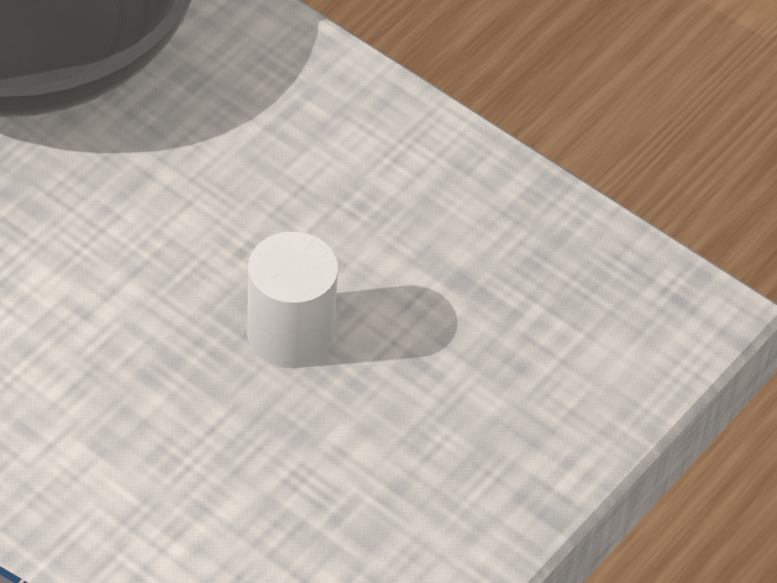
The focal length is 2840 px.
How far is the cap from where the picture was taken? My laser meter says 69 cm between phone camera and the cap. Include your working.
Depth = 69.0 cm (given)
So the depth is 69.0 cm.
